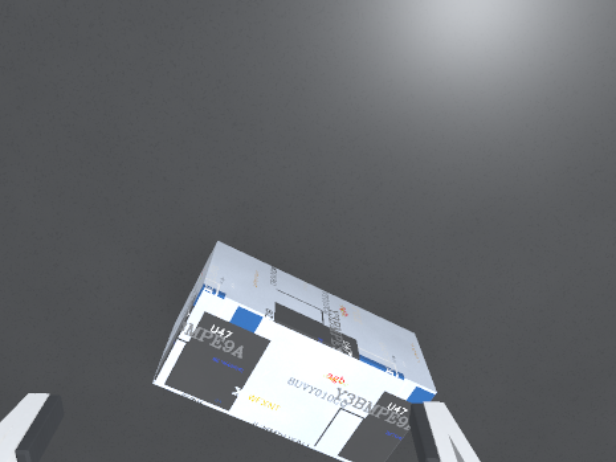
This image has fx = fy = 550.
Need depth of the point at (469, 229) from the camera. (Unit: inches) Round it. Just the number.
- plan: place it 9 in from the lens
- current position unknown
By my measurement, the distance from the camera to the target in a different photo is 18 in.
10
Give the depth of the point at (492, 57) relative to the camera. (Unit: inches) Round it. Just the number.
9
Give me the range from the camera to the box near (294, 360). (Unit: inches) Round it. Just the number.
9
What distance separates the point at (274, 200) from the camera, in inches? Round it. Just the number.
10
